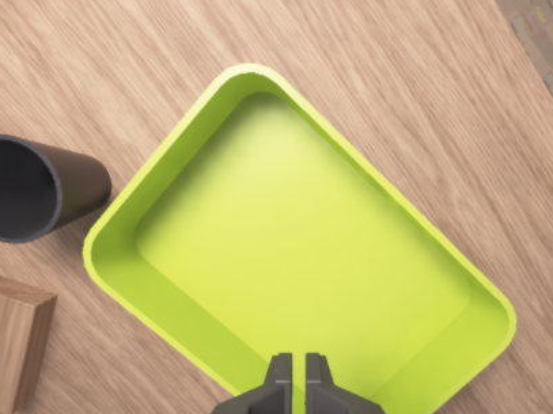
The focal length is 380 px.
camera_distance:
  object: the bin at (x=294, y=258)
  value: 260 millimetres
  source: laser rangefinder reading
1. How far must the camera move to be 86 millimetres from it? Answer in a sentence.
That would be 174 millimetres.
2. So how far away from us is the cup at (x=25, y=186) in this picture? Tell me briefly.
246 millimetres.
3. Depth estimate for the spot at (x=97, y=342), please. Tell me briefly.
283 millimetres.
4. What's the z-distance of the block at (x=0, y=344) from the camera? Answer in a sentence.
It's 262 millimetres away.
